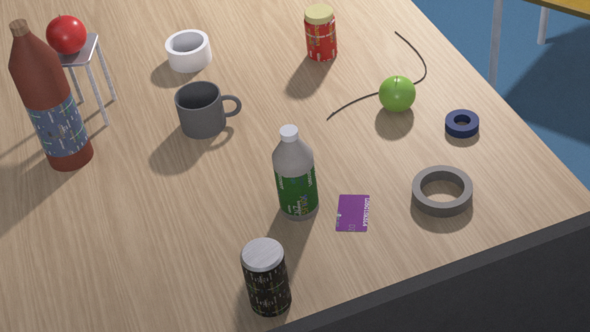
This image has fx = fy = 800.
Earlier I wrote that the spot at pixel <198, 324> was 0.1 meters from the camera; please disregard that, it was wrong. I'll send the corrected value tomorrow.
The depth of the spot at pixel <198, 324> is 1.3 meters.
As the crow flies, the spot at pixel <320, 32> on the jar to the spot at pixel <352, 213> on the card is 0.4 meters.
